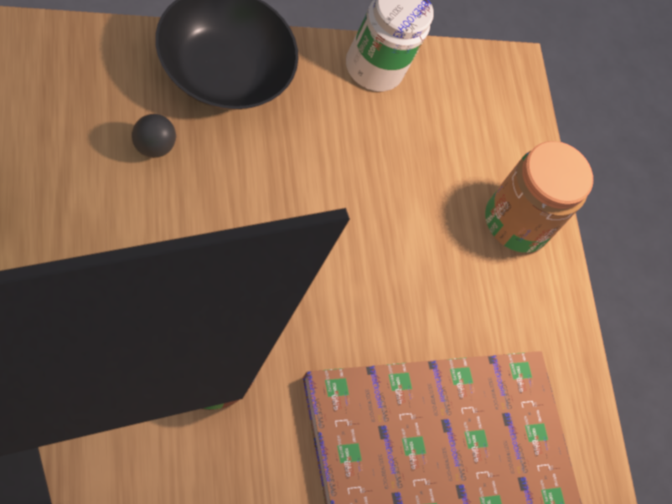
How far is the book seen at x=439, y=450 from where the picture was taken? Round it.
I'd say 1.16 metres.

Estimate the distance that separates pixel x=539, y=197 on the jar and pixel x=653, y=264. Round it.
Roughly 1.12 metres in a straight line.

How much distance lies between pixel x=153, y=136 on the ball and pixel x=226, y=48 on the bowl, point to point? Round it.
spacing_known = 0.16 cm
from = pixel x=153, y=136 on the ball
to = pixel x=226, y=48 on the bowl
That 0.16 cm doesn't fit this picture. I'd estimate 0.16 metres.

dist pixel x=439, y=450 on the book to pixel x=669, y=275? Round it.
approx 1.22 metres

